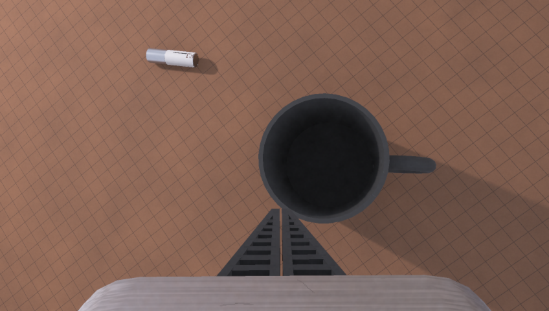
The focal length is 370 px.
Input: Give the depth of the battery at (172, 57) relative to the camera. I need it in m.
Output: approximately 0.355 m
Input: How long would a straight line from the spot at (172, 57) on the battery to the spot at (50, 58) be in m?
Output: approximately 0.151 m
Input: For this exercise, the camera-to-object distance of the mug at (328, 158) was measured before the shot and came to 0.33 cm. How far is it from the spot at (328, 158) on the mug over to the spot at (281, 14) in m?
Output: approximately 0.146 m
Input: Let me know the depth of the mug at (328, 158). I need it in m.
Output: Roughly 0.33 m. The 0.33 cm figure must have the wrong number or unit.
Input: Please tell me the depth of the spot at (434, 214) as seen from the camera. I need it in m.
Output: approximately 0.314 m
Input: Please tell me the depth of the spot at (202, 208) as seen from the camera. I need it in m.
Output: approximately 0.353 m
